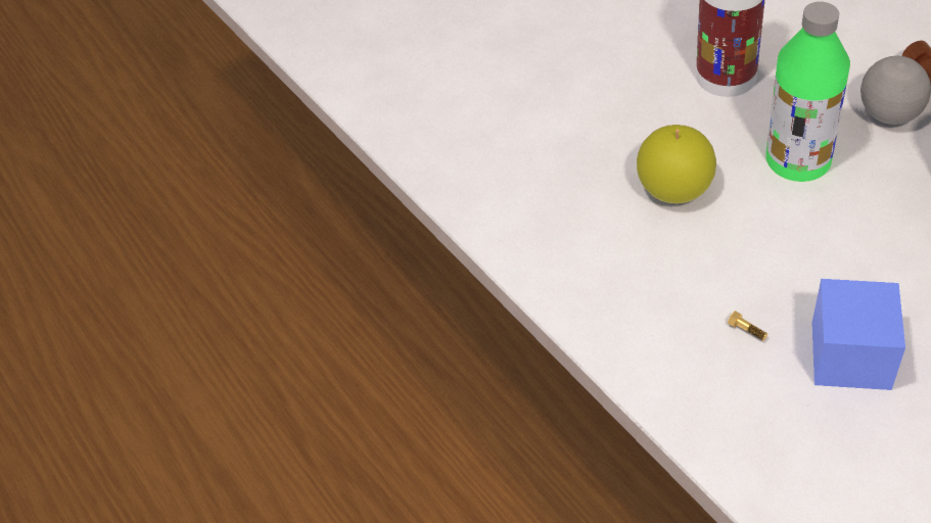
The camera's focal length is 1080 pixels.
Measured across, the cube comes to 7 centimetres.
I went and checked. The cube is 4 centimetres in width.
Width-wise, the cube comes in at 4 centimetres.
